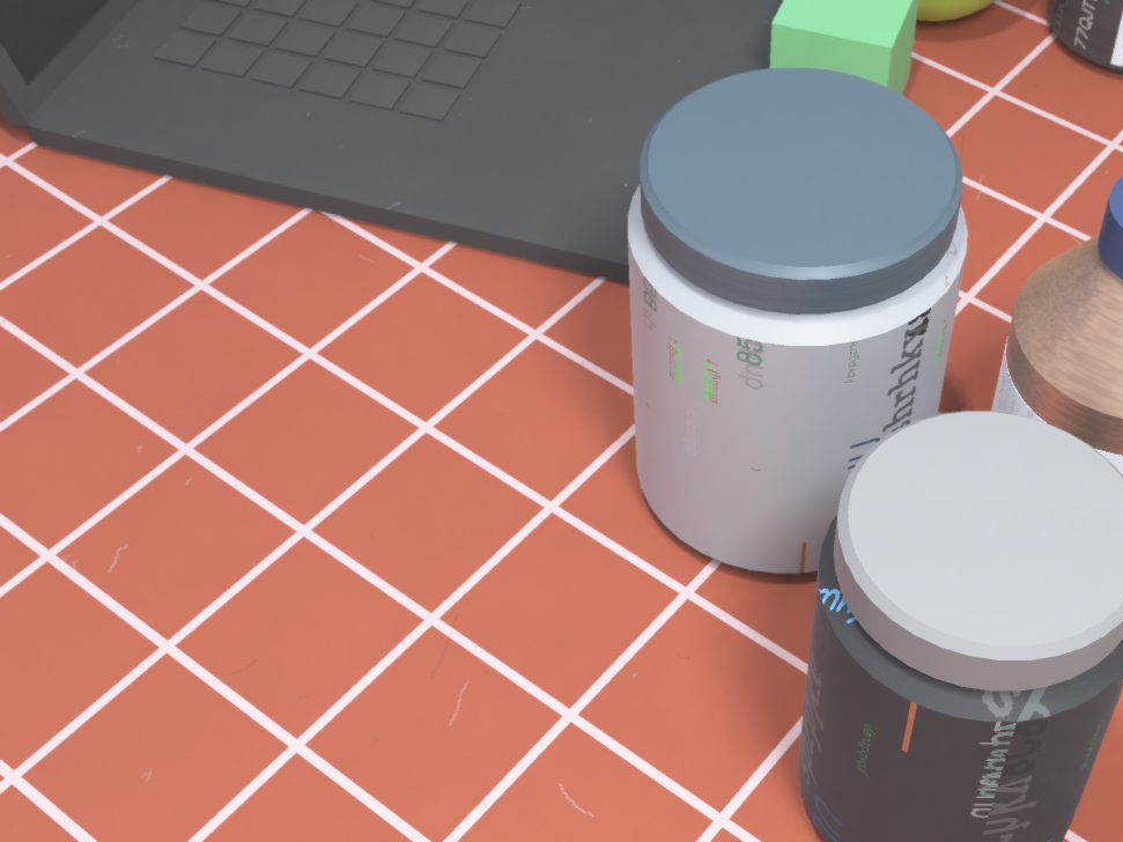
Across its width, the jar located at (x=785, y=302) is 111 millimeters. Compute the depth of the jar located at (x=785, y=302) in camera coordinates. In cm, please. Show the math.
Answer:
Physical size = 11.1 cm, as given
Edges: (632, 320), (953, 320)
Size in the image = 953 - 632 = 321 px
Focal length ≈ 1630 px
Depth = focal length * physical size / size in the image = 1630 * 11.1 / 321 = 56.4 cm
